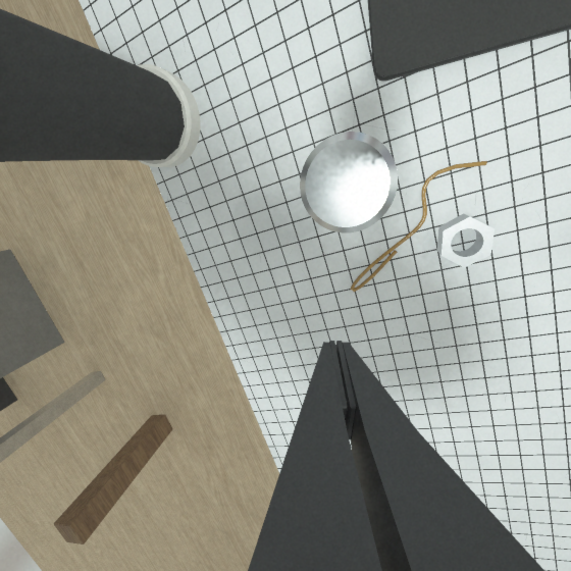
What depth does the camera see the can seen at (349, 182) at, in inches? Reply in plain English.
Measured from the camera, the can seen at (349, 182) is 6 in away.
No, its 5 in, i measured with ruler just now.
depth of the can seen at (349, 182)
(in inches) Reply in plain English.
The camera sees the can seen at (349, 182) at a depth of 5 in.
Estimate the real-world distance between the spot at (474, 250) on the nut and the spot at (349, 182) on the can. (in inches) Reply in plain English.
Going straight from the spot at (474, 250) on the nut to the spot at (349, 182) on the can covers 5 in.
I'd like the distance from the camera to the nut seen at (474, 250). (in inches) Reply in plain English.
The nut seen at (474, 250) is at a depth of 8 in.
